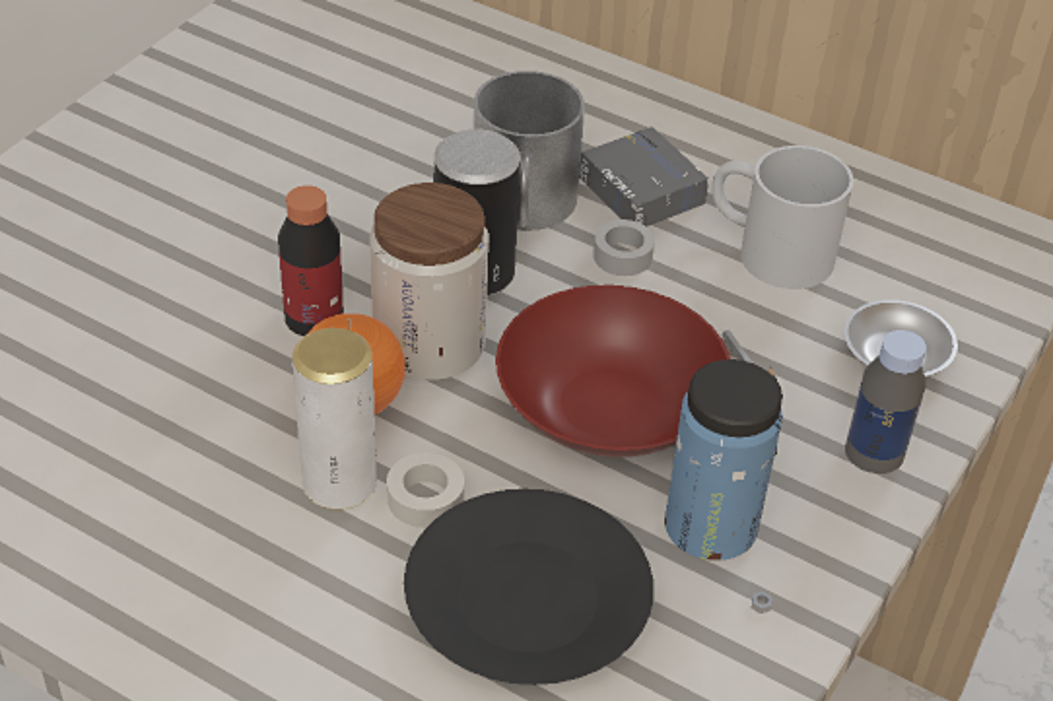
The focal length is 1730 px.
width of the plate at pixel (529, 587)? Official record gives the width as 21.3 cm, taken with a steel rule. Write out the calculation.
Physical span ≈ 21.3 cm (your figure)
Answer: 21.3 cm
